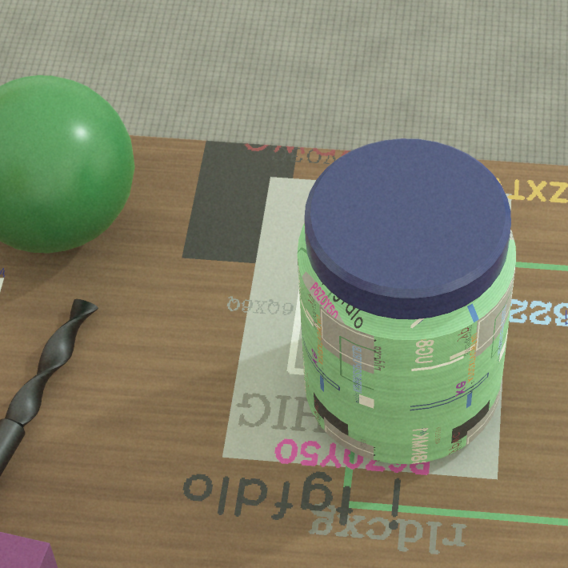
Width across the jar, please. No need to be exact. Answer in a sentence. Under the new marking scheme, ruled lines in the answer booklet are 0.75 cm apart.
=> The width across the jar works out to 7 cm.
